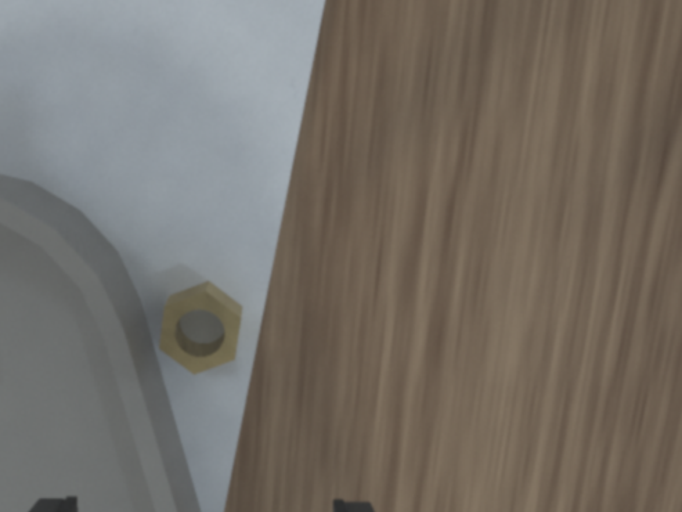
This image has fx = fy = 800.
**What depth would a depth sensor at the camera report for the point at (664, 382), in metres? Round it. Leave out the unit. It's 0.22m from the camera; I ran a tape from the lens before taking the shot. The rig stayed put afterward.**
0.22

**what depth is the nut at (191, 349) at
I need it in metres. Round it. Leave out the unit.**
0.2

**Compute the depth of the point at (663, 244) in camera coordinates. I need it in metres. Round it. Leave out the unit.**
0.21

